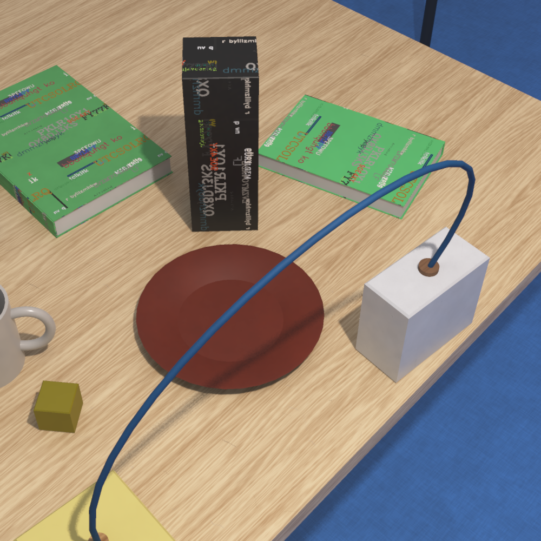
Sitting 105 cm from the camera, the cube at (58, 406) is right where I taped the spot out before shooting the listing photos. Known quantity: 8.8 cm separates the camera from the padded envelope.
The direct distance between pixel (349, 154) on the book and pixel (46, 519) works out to 70 cm.
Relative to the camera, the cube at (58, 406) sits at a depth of 105 cm.
